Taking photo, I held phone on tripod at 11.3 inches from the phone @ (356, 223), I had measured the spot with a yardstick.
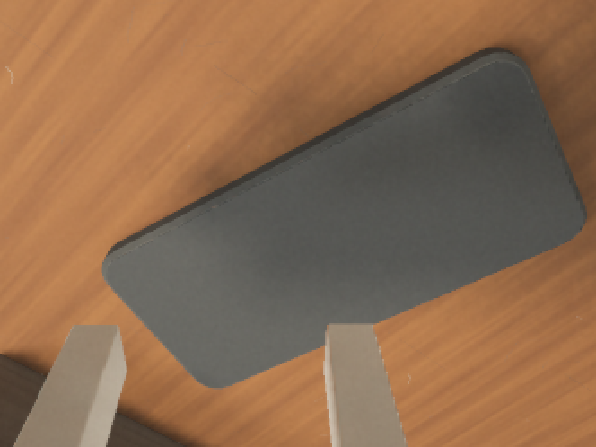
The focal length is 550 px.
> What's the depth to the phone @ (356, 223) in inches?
11.3
